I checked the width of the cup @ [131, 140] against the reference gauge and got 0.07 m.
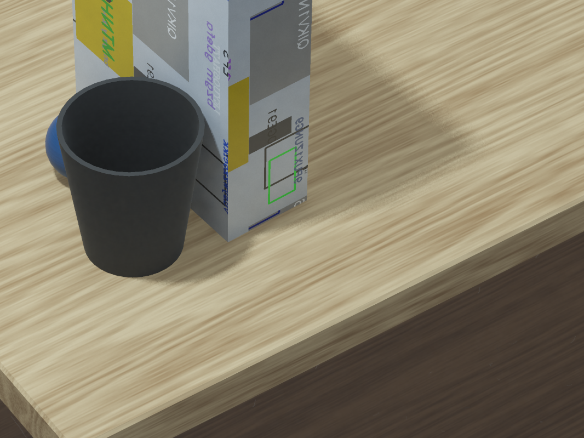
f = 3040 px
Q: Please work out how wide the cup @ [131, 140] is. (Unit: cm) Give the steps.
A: Actual size = 7.0 cm (your figure)
Answer: 7.0 cm
